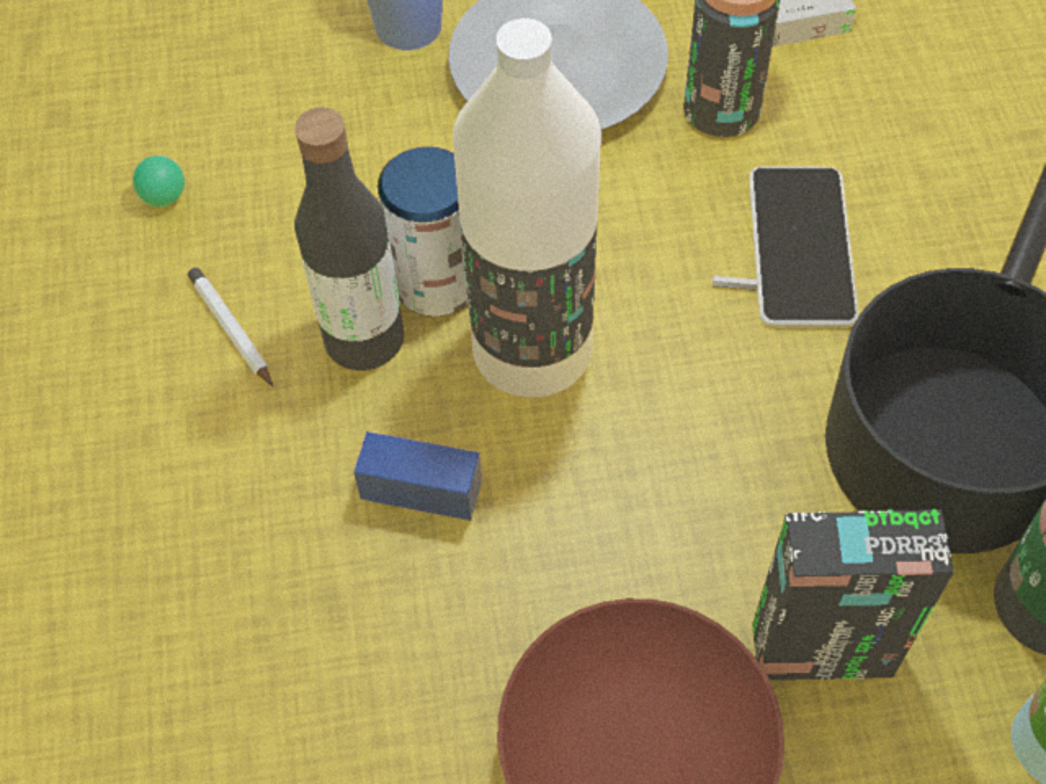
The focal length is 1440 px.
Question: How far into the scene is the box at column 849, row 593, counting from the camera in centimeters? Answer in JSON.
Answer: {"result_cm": 80.2}

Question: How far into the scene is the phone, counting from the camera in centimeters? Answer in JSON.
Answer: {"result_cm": 108.7}

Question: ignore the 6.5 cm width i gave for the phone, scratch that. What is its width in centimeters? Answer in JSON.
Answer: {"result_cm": 7.1}

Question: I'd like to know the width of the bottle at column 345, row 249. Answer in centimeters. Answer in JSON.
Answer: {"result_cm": 5.8}

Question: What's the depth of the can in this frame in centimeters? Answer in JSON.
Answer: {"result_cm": 97.7}

